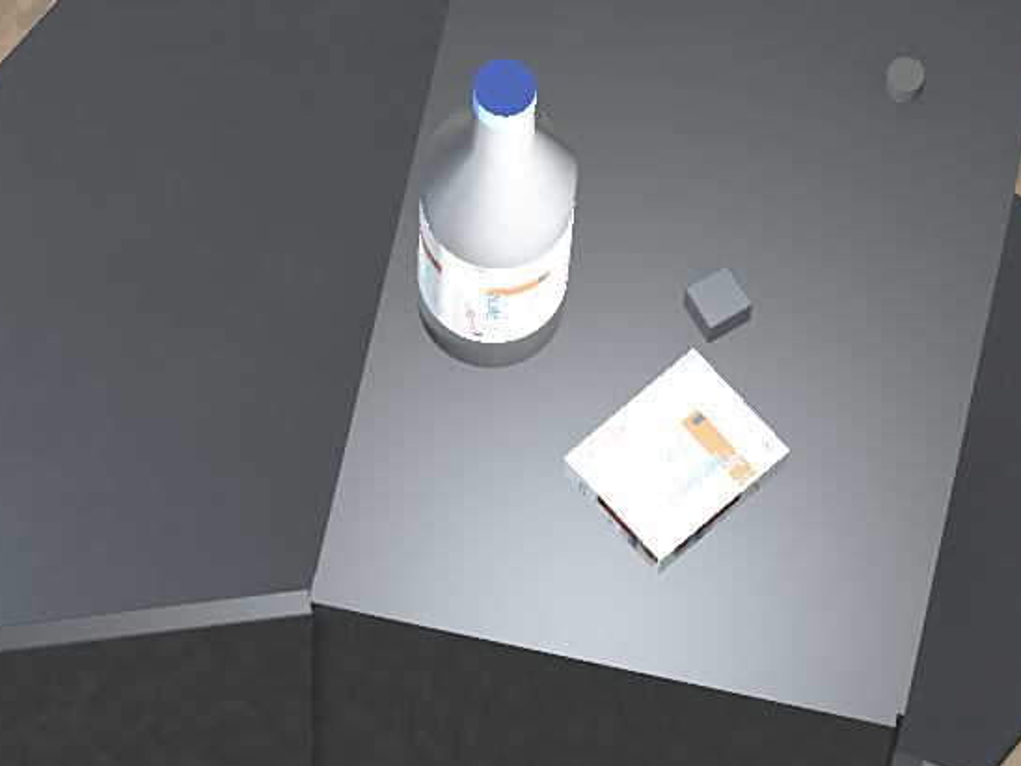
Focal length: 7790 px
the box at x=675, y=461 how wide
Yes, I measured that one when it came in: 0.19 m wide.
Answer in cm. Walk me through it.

Real span ≈ 19.0 cm (given)
No estimate is needed, so the answer is 19.0 cm.
